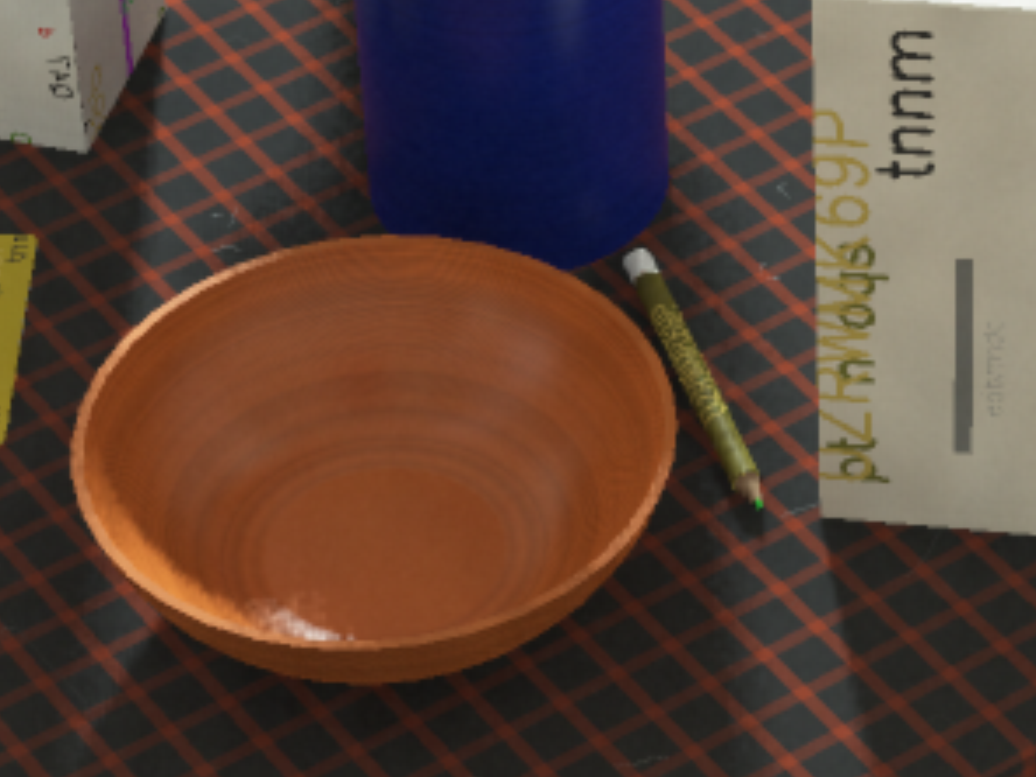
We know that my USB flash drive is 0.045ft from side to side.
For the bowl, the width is 0.5ft.
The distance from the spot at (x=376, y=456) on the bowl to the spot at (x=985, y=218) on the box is 0.6ft.
